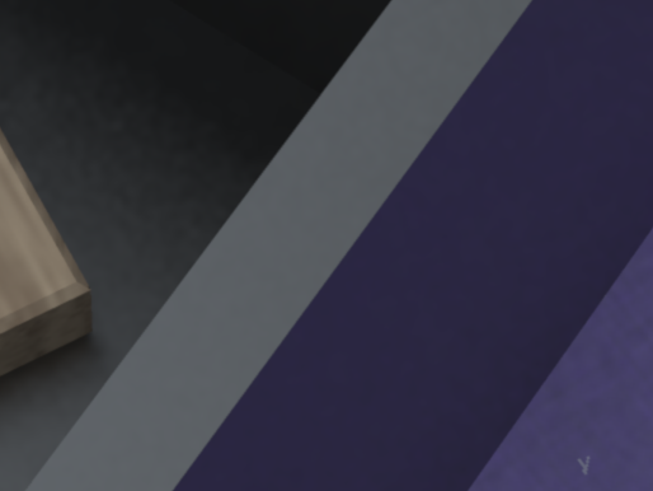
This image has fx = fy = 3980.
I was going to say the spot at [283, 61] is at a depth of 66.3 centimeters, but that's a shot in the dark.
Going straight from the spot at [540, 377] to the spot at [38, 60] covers 8.8 centimeters.
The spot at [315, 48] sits 57.2 centimeters from the camera.
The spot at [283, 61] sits 58.2 centimeters from the camera.
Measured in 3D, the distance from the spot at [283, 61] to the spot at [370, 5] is 3.5 centimeters.
